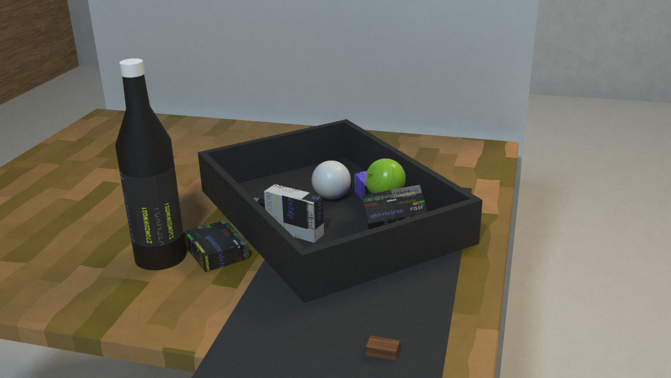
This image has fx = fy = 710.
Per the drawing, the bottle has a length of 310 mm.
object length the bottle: 310 mm
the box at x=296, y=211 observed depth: 1103 mm
